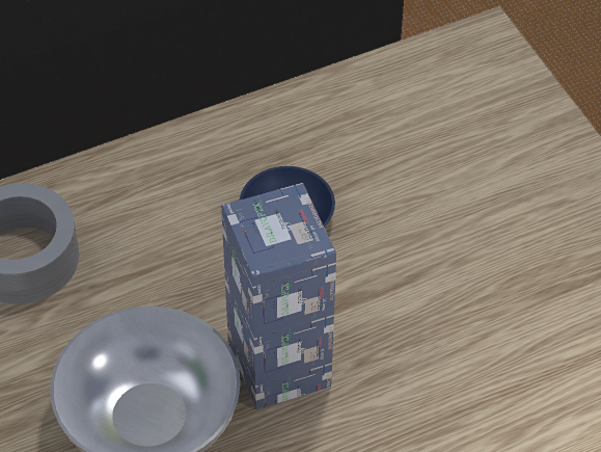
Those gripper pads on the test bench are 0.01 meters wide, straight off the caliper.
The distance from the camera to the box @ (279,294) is 1.38 meters.
